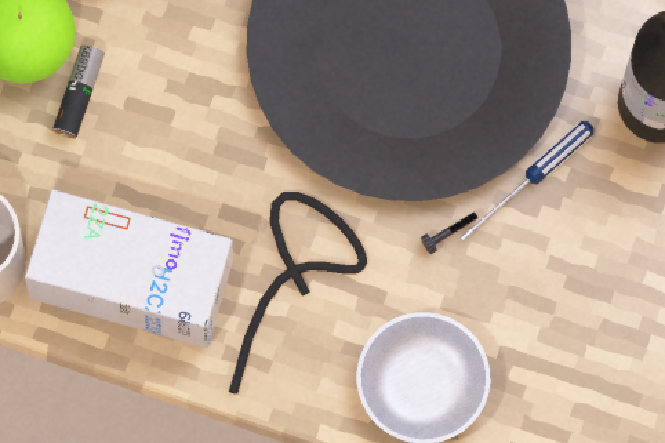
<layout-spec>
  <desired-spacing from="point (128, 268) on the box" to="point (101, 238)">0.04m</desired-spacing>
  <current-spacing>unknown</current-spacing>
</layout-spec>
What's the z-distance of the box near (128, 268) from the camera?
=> It's about 3.08m away.
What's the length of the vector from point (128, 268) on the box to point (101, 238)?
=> My estimate is 0.03m.
